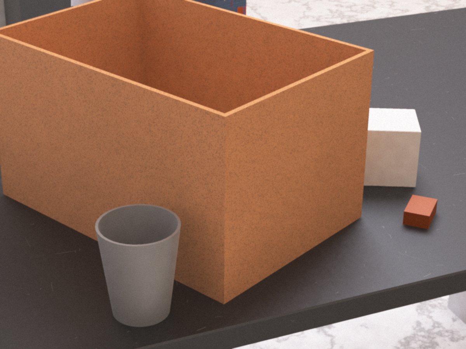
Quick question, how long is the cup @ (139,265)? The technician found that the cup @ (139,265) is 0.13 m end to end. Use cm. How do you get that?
Actual span: about 13.0 cm, as given
So the length is 13.0 cm.
